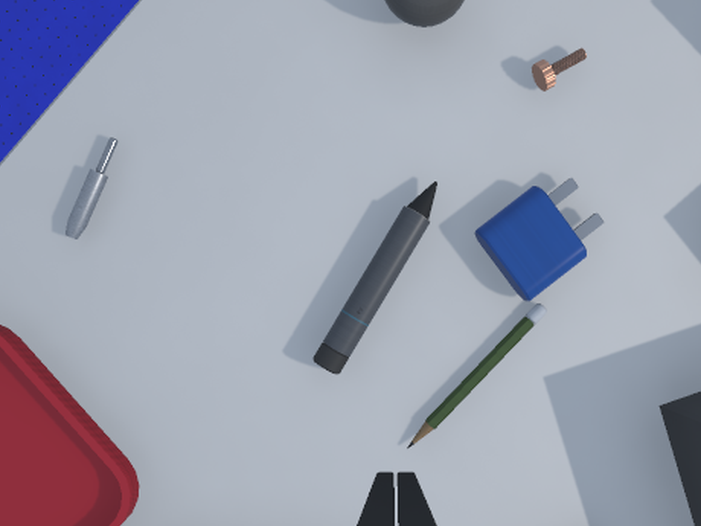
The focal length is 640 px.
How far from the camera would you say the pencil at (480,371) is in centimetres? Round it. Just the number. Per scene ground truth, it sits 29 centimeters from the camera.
29
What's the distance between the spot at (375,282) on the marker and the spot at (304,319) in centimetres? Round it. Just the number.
4
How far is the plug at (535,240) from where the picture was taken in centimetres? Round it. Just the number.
28
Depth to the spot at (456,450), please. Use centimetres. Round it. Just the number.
29
